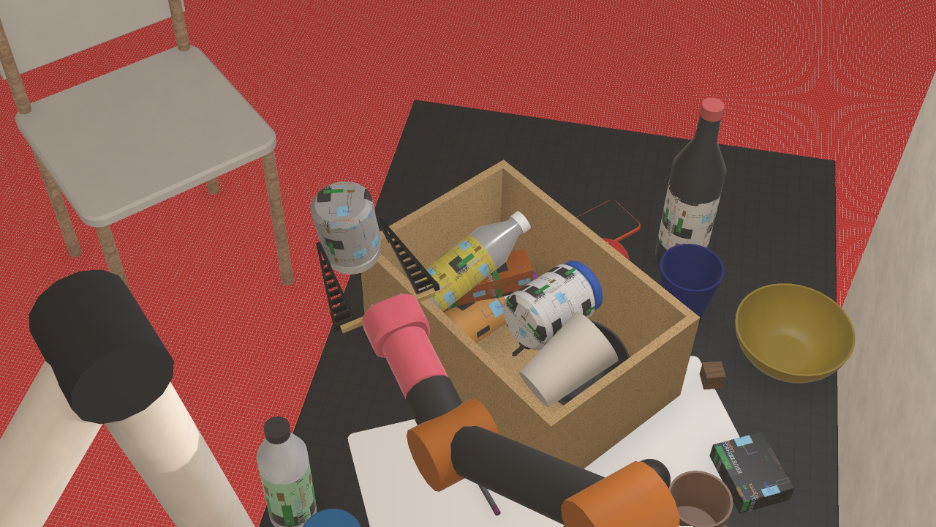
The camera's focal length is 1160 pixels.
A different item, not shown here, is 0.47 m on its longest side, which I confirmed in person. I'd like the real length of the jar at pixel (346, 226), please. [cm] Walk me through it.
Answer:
Depth ≈ 136.0 cm
Endpoints: (336, 183), (358, 272)
Span in the image = √((358 - 336)² + (272 - 183)²) = 92 px
Actual span = depth · span in the image / focal length = 136.0 · 92 / 1160 = 10.8 cm
